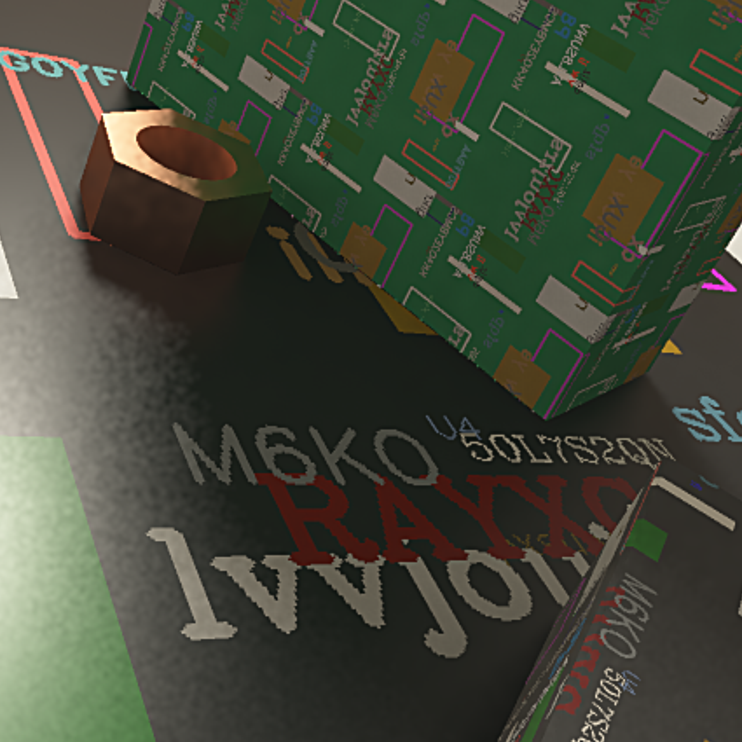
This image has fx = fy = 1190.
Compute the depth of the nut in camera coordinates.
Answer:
263 mm.
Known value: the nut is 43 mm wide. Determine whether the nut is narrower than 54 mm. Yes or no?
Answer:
Yes.
